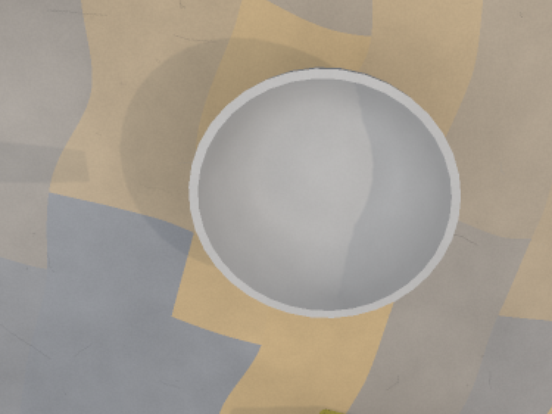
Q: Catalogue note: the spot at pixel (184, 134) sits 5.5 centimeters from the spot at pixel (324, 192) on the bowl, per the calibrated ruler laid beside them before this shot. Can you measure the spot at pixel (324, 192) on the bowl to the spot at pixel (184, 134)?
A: 5.5 centimeters
